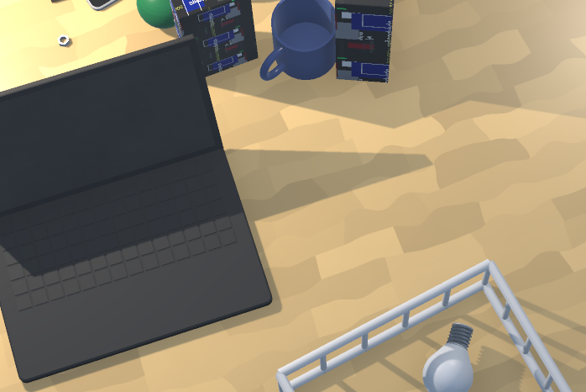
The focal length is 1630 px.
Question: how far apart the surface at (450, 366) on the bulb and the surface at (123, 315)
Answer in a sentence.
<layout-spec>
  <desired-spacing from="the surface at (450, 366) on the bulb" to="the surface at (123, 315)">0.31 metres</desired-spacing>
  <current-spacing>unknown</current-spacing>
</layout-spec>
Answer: The Euclidean distance from the surface at (450, 366) on the bulb to the surface at (123, 315) measures 0.38 metres.

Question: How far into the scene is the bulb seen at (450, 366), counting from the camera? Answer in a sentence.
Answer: Seen from the camera, the bulb seen at (450, 366) lies at a depth of 1.81 metres.

